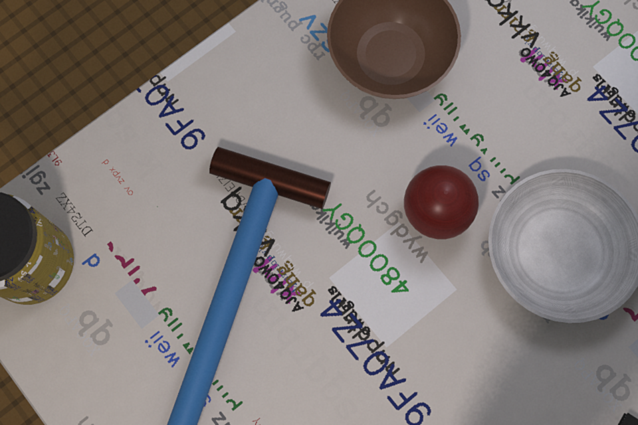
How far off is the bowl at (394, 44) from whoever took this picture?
approx. 34.4 in
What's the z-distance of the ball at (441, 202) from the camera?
approx. 30.4 in
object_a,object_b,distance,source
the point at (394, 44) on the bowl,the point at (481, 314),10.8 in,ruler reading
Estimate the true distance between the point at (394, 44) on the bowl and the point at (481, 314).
10.8 in
